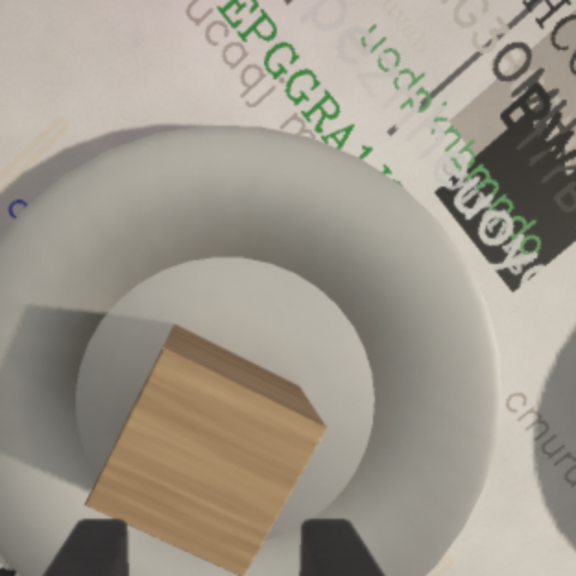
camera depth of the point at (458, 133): 20.6cm
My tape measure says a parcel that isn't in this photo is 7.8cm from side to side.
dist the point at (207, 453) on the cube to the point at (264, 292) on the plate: 6.7cm
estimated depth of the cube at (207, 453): 14.6cm
